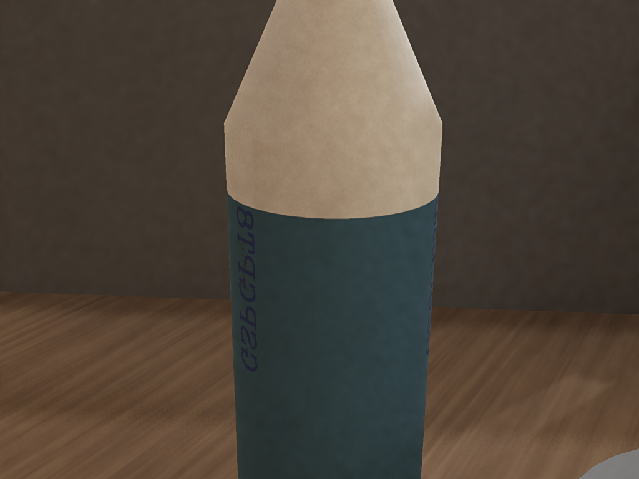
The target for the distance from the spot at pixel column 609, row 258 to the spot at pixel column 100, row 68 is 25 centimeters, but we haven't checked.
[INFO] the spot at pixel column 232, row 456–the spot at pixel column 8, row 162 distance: 21.3 centimeters
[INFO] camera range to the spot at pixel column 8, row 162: 38.9 centimeters
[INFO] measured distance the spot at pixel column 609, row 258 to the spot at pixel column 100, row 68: 27.8 centimeters
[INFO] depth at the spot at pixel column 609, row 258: 38.2 centimeters
